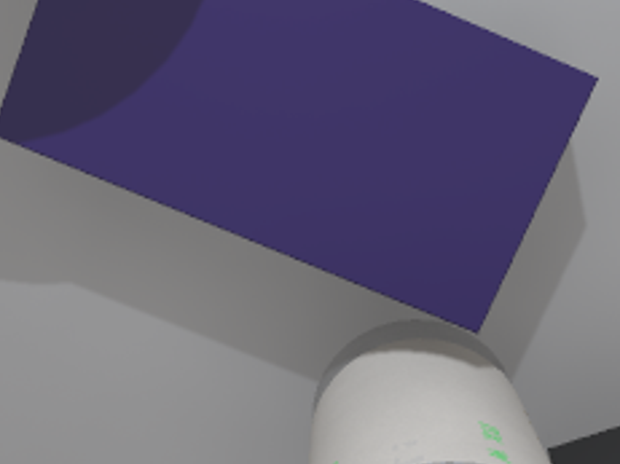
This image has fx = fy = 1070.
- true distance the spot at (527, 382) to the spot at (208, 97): 101 mm
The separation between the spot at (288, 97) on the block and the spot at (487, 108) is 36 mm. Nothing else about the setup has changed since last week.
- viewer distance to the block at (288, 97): 195 mm
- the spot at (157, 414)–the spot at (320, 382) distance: 39 mm
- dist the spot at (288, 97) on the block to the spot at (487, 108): 36 mm
